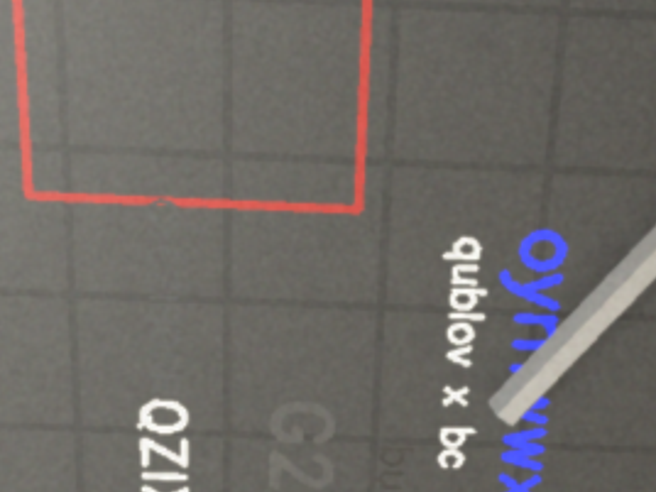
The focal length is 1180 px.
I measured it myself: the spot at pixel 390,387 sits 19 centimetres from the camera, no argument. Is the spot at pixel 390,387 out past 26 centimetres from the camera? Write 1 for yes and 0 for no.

0

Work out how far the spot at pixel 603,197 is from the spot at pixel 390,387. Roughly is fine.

around 5 centimetres

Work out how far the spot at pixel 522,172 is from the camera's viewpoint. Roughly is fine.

around 17 centimetres

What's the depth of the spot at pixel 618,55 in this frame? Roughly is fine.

around 17 centimetres

